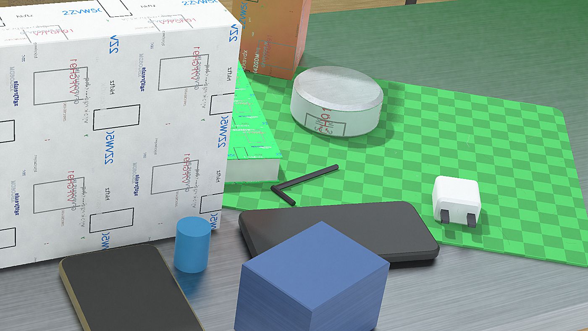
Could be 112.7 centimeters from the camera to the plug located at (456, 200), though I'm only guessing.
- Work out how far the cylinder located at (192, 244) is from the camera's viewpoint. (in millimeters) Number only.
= 784
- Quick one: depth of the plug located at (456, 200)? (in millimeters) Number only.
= 883
